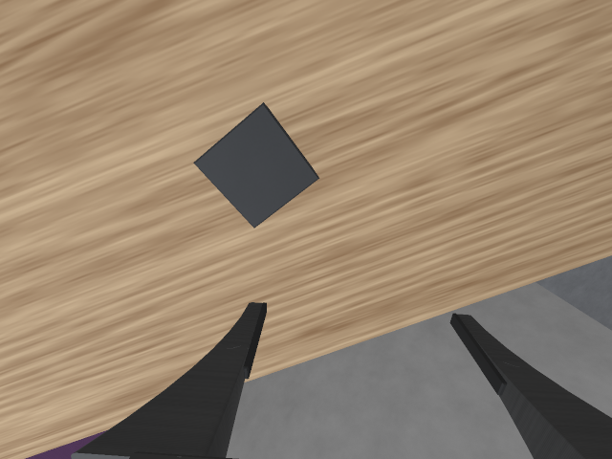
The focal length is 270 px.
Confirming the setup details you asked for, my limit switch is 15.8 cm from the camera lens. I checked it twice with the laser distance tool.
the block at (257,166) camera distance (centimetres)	12.3
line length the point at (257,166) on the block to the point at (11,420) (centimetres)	30.7
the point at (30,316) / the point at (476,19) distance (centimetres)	33.7
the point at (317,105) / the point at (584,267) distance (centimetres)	154.7
